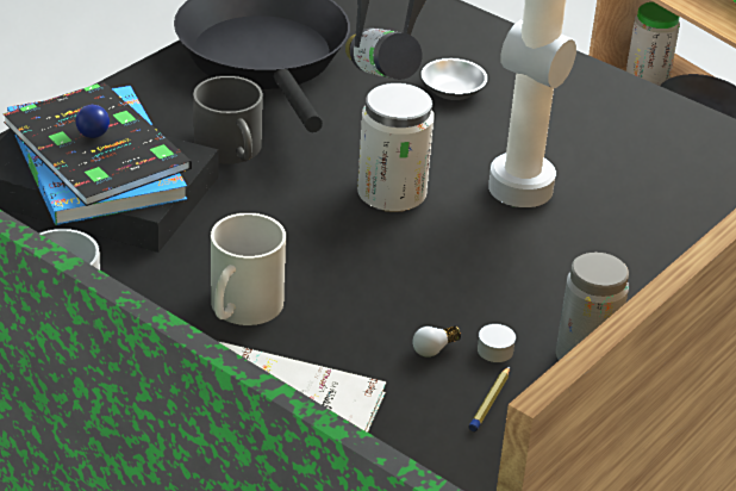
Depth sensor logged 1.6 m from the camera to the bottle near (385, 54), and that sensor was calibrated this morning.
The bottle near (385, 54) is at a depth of 1.6 m.
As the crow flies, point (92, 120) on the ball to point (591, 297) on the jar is 0.6 m.
